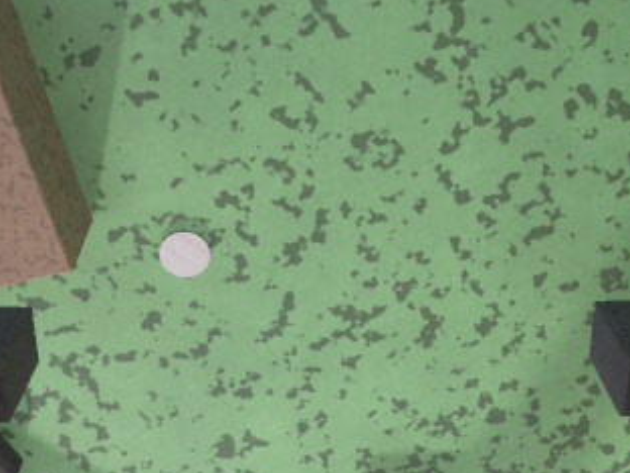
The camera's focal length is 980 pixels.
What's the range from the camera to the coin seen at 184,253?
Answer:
40.3 cm
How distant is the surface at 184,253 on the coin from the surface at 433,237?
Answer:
10.3 cm
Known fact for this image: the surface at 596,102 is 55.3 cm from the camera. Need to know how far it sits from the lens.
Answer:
55.3 cm
